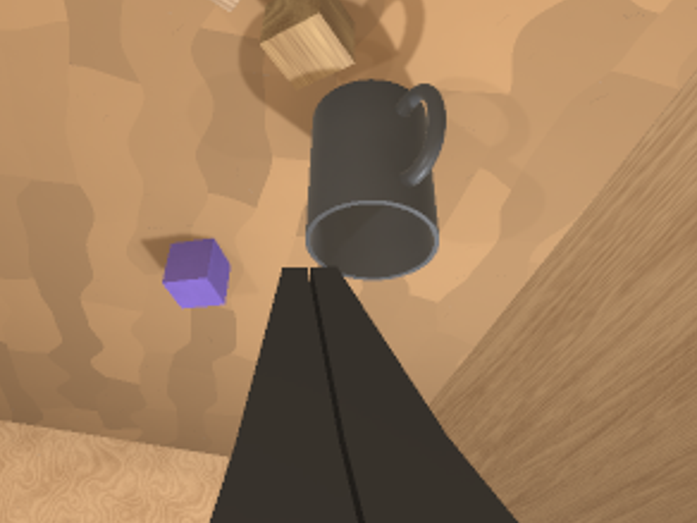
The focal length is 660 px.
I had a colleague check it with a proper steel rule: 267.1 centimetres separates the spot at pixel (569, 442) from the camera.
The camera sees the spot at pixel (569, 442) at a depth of 267.1 centimetres.
